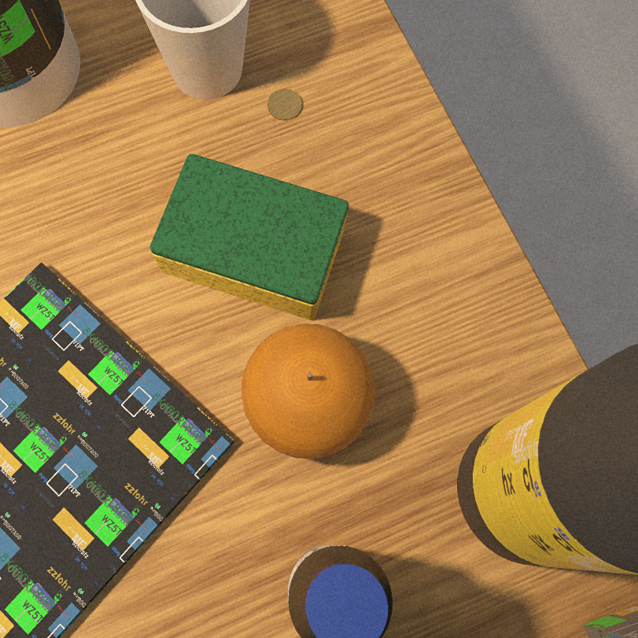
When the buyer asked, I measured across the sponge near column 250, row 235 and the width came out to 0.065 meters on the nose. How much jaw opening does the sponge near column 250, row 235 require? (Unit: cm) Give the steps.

Physical span = 6.5 cm (your figure)
There's nothing to calculate: the width is 6.5 cm.
